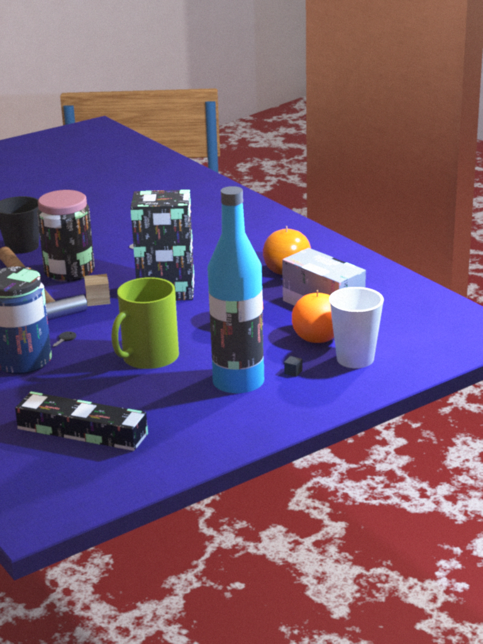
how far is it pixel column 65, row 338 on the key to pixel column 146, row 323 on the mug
Around 0.6 ft.
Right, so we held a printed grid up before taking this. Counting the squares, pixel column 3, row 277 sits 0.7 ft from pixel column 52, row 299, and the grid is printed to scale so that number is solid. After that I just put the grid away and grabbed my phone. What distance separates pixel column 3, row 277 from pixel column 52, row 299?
0.7 ft
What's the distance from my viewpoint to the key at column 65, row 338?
It's 6.6 ft away.
